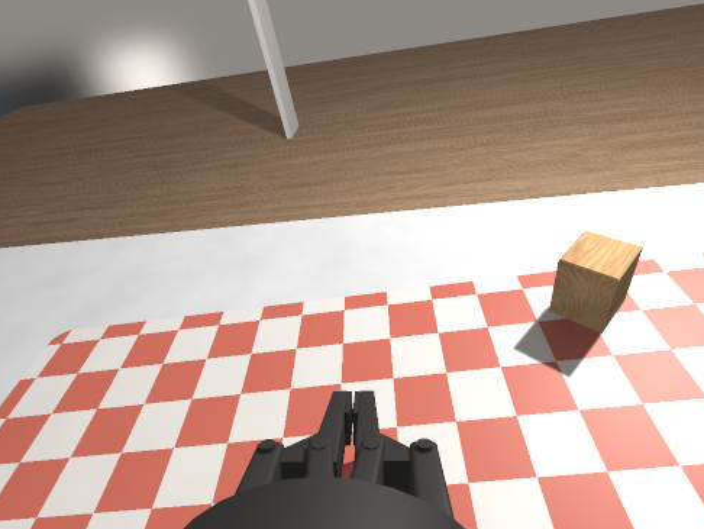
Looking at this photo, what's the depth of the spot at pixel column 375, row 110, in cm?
278
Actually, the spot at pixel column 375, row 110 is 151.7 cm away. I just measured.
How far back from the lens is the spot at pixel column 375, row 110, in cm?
151.7
